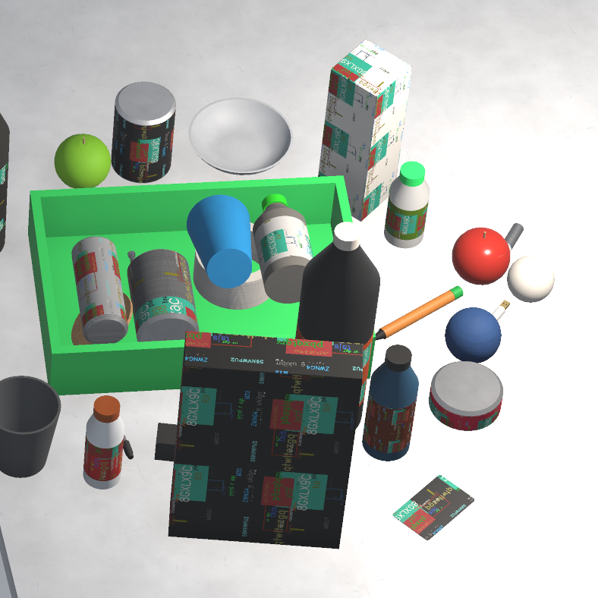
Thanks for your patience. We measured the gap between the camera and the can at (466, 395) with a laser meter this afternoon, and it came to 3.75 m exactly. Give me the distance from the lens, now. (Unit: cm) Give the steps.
Depth ≈ 375.0 cm, as given
No estimate is needed, so the answer is 375.0 cm.
